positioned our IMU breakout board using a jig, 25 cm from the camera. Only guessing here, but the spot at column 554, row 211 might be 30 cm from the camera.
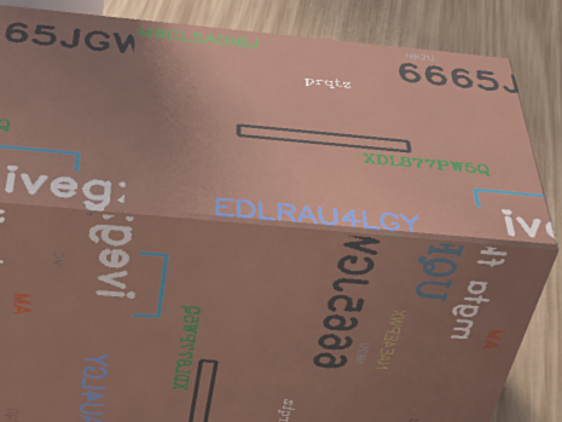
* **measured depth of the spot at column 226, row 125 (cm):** 29.3
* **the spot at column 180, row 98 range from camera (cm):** 29.8
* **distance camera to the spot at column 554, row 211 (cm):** 40.9
